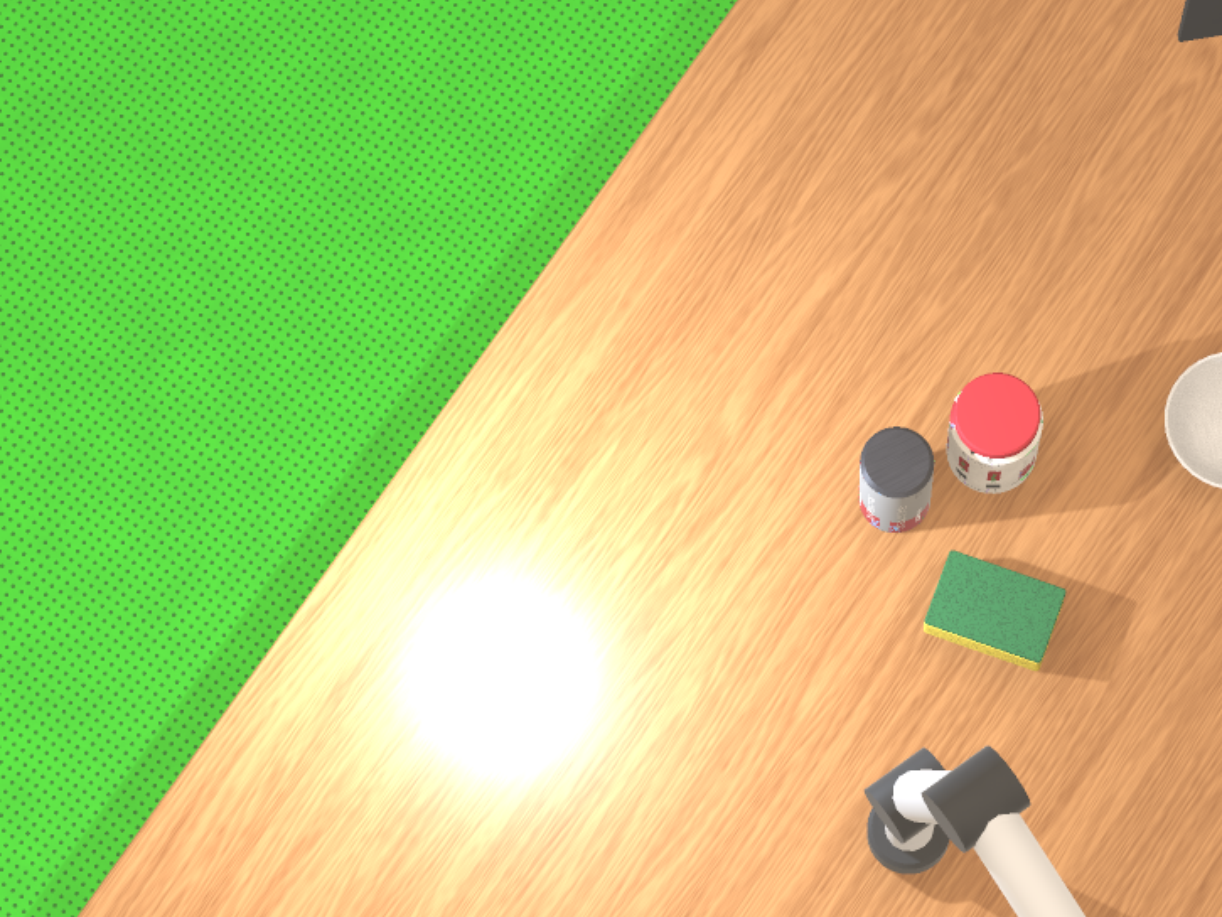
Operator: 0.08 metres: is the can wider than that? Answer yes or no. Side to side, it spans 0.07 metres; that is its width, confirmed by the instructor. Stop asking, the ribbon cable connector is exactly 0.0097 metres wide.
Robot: No.
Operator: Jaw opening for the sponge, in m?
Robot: 0.09 metres.
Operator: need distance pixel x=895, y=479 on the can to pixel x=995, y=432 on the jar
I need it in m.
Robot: 0.11 metres.
